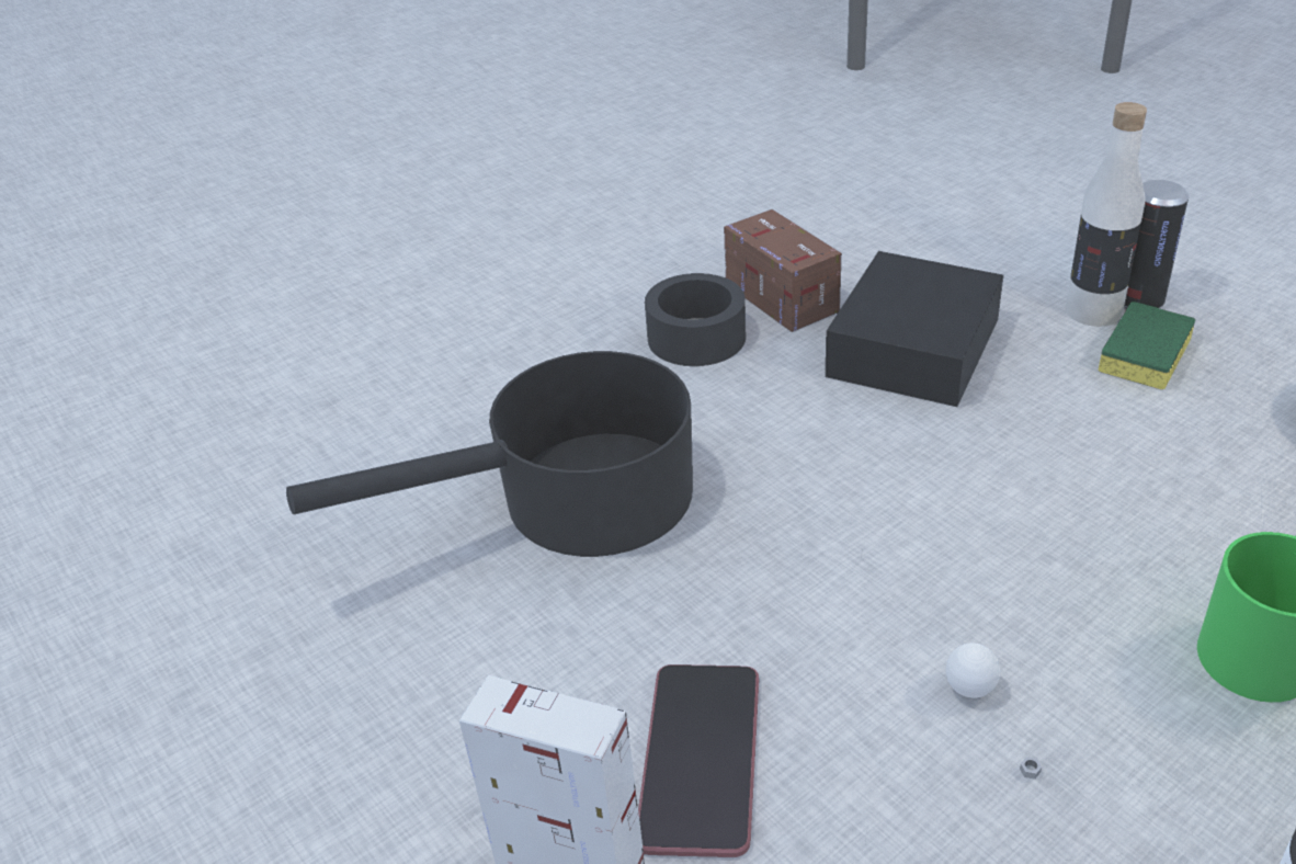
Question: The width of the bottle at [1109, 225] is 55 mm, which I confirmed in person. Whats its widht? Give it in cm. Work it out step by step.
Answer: True span ≈ 5.5 cm, as given
So the width is 5.5 cm.
